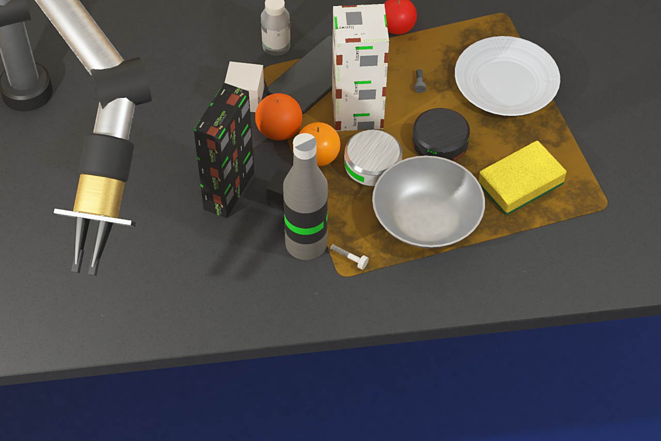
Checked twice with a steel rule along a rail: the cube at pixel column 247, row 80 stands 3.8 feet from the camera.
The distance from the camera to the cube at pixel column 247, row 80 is 3.8 feet.
